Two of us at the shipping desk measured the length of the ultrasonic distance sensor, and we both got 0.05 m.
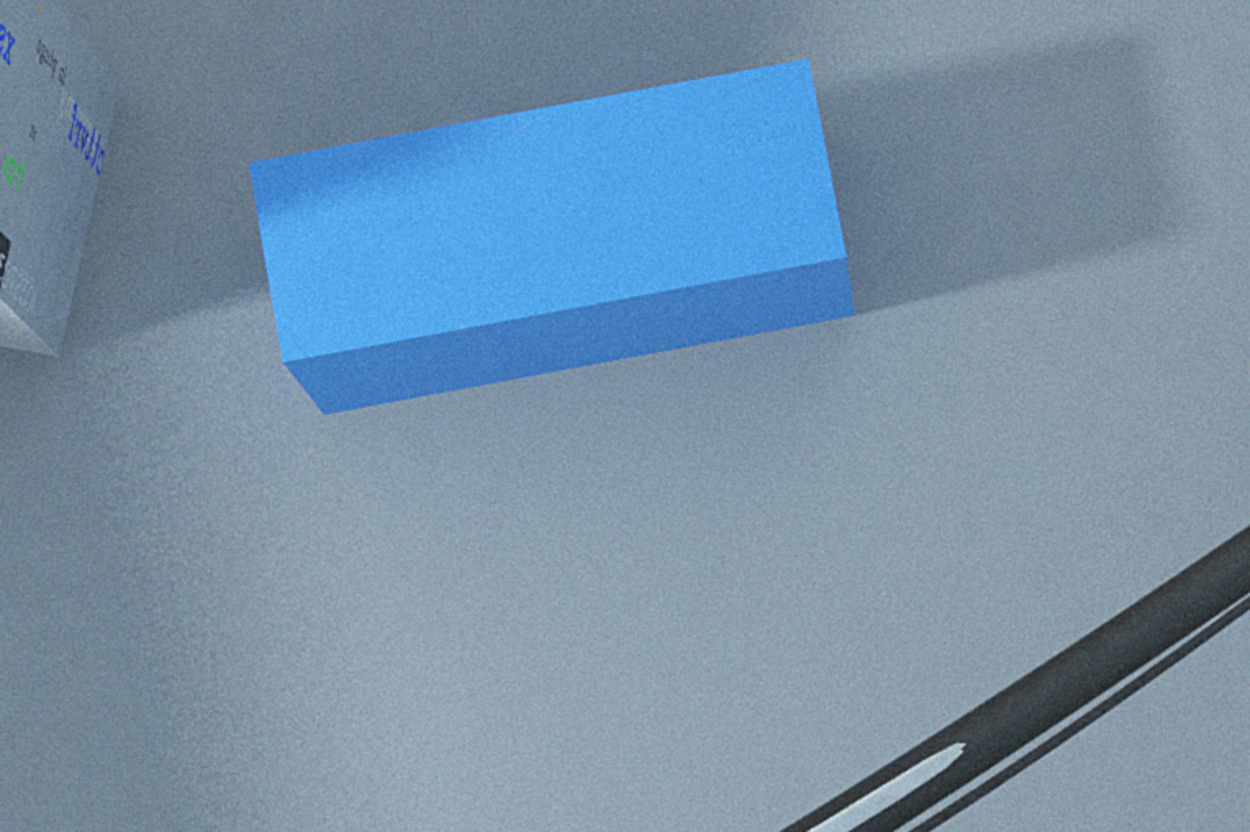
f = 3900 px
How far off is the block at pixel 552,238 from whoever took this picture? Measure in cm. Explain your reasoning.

Actual size ≈ 16.1 cm
Endpoints: (271, 291), (831, 187)
Size in pixels = √((831 - 271)² + (291 - 187)²) = 570 px
Depth = focal length × actual size / size in pixels = 3900 × 16.1 / 570 = 110.2 cm
